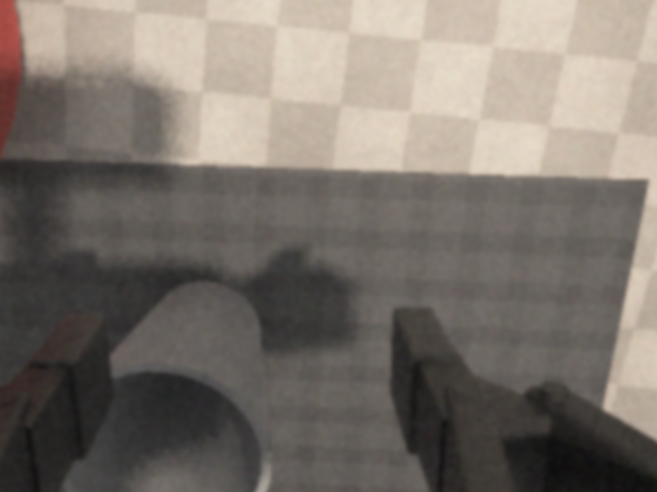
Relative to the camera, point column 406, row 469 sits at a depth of 320 millimeters.
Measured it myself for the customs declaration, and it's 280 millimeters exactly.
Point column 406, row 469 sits 280 millimeters from the camera.
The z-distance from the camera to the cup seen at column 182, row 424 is 235 millimeters.
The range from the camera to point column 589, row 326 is 260 millimeters.
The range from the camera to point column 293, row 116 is 231 millimeters.
